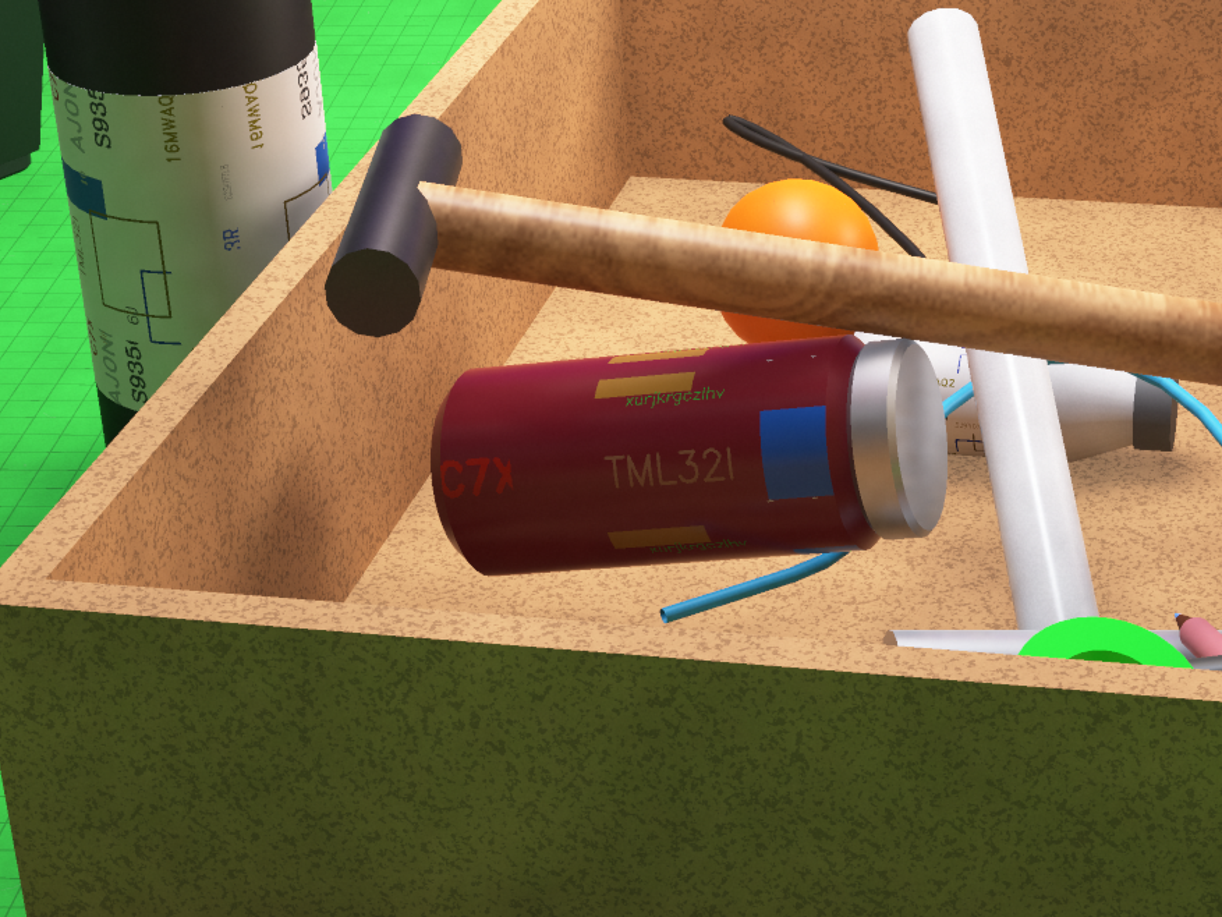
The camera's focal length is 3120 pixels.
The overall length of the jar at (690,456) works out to 156 mm.
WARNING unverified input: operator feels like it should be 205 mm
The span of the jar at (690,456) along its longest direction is 156 mm.
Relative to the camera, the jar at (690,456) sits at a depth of 924 mm.
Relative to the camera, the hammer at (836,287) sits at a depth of 920 mm.
